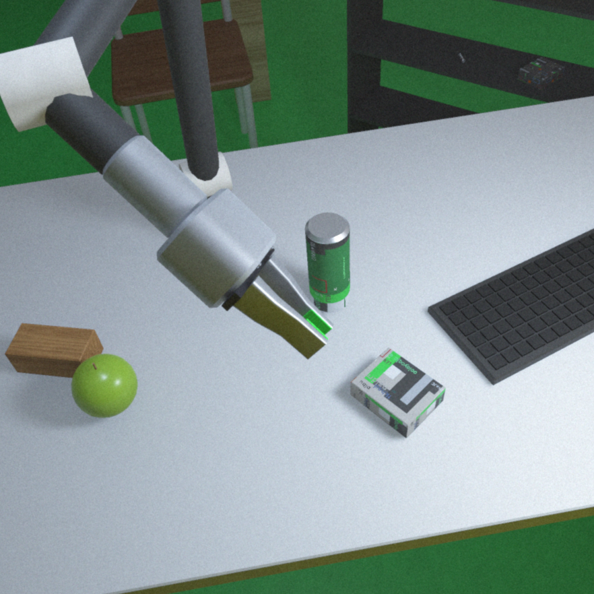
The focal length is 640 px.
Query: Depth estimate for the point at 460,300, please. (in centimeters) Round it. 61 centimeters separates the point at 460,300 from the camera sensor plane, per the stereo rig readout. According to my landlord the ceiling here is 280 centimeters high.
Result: 61 centimeters
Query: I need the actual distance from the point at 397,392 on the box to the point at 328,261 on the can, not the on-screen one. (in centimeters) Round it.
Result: 13 centimeters
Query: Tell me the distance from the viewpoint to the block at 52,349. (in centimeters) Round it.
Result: 58 centimeters
